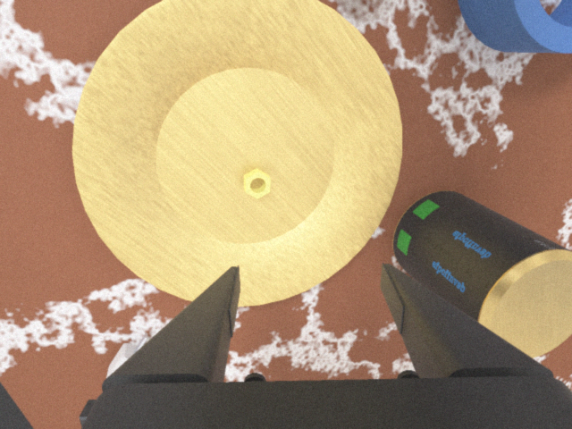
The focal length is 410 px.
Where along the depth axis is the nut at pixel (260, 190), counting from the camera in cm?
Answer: 27 centimetres
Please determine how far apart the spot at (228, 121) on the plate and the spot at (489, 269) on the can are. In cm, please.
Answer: 17 centimetres
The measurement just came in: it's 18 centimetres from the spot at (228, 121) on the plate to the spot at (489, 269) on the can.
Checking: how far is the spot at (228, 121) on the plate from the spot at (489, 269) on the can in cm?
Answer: 18 centimetres
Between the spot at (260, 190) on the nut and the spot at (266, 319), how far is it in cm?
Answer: 11 centimetres
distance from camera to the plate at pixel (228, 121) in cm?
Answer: 26 centimetres
